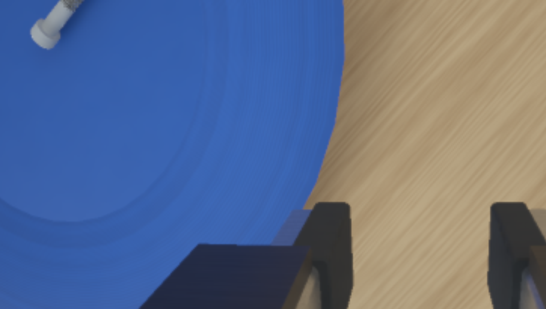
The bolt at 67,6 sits 213 mm from the camera.
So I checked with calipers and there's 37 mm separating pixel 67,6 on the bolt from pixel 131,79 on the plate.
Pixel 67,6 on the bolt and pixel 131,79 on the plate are 37 mm apart.
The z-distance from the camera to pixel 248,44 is 187 mm.
